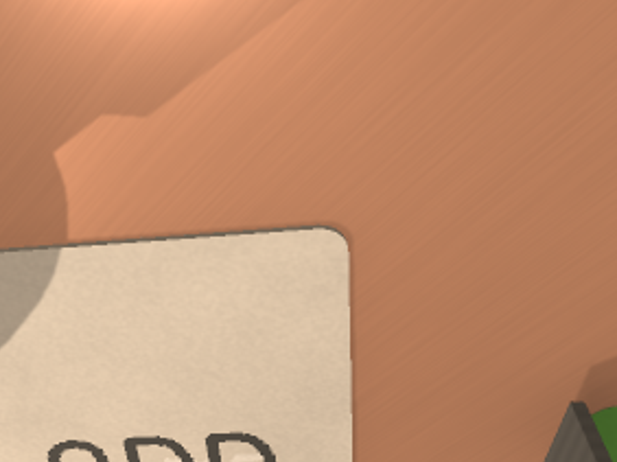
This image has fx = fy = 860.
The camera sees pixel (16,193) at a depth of 9.3 centimeters.
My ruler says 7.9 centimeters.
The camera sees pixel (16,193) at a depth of 7.9 centimeters.
